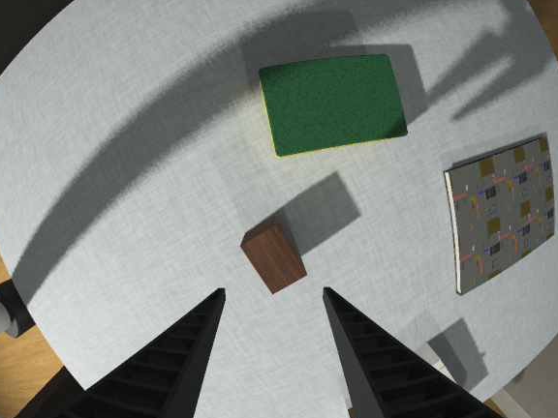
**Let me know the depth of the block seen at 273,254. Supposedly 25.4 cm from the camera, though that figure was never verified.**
Approx. 19.9 cm

